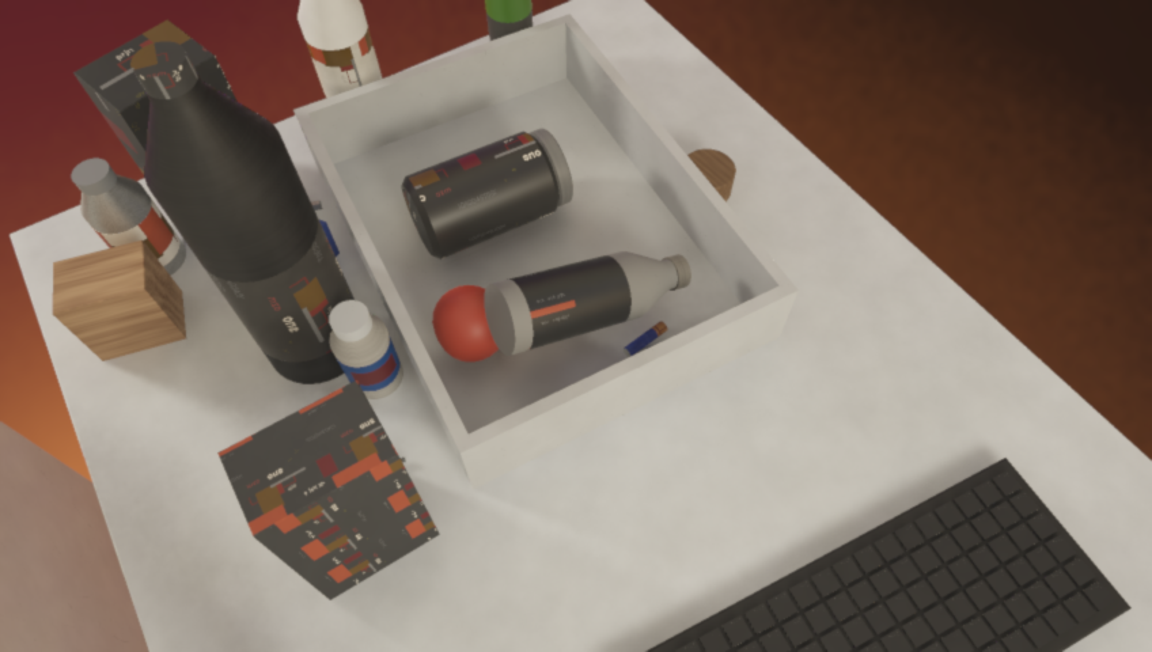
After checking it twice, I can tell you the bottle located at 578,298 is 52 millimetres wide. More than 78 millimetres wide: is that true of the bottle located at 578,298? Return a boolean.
False
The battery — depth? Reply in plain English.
That's 630 millimetres.
